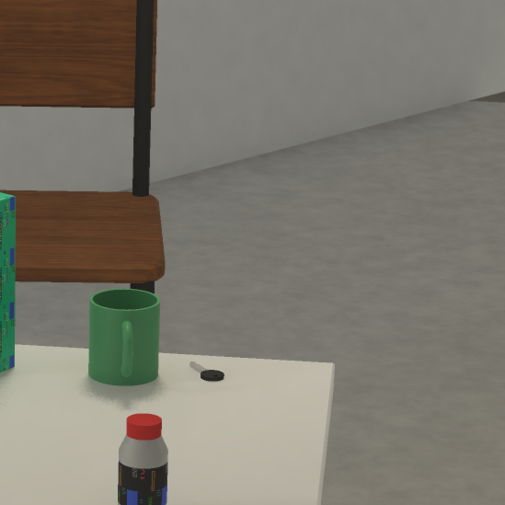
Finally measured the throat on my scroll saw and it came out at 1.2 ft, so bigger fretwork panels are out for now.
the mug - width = 0.2 ft
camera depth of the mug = 7.7 ft
